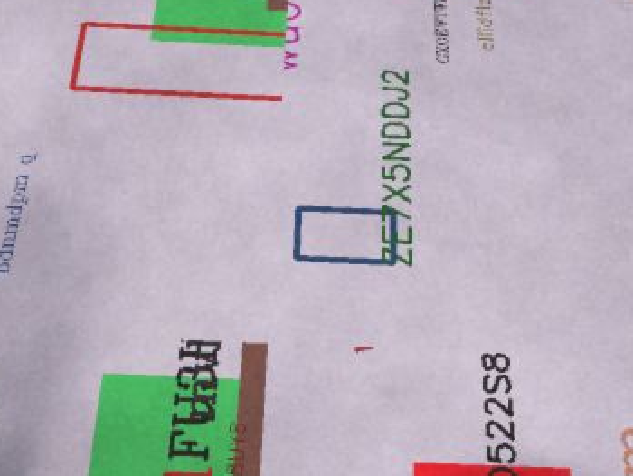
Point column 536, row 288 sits 42 centimetres from the camera.
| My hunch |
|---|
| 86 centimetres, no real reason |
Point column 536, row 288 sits 42 centimetres from the camera.
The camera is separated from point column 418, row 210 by 44 centimetres.
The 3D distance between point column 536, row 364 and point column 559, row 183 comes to 8 centimetres.
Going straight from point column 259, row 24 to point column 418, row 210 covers 12 centimetres.
